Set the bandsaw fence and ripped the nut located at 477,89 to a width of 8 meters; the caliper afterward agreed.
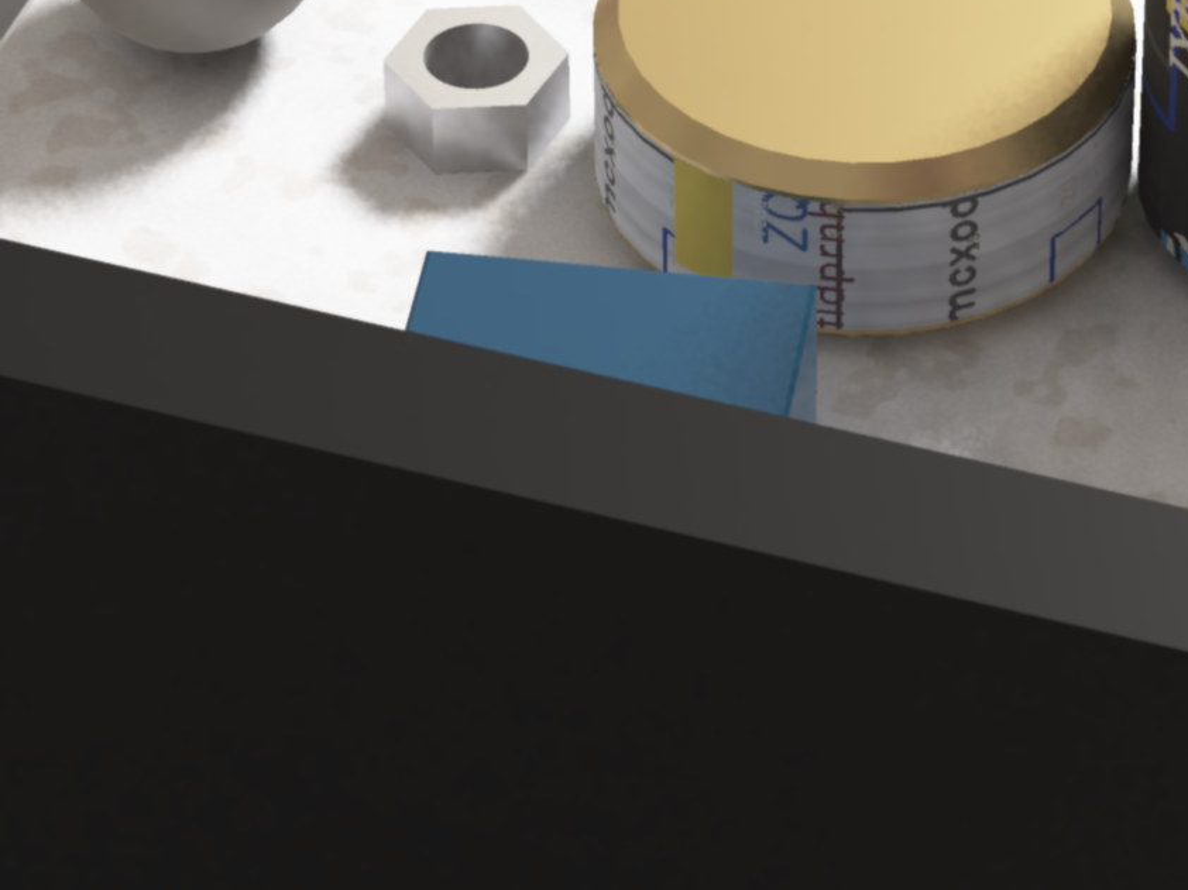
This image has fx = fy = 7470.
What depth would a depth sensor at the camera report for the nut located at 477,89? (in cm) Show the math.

8 meters can't be right, so I'll go by the picture.
Actual size ≈ 2.9 cm
Edges: (384, 93), (568, 85)
Size in the image = √((568 − 384)² + (93 − 85)²) = 184 px
Distance = focal length × actual size / size in the image = 7470 × 2.9 / 184 = 117.7 cm
